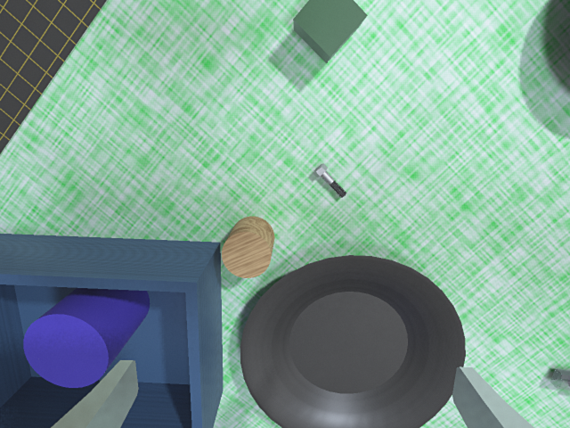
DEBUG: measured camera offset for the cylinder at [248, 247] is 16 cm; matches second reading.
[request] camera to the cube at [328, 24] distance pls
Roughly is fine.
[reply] 14 cm
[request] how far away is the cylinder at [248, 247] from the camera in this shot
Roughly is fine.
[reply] 16 cm
